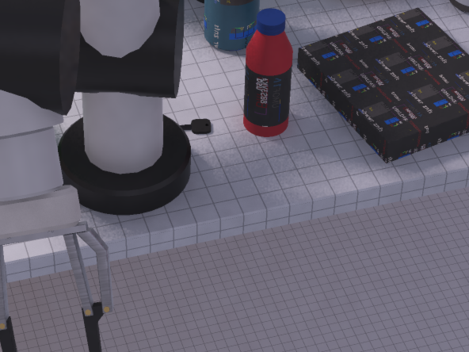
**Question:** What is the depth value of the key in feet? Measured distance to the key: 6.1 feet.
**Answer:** 6.1 feet.

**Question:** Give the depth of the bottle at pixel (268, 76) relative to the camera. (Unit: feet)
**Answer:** 5.9 feet.

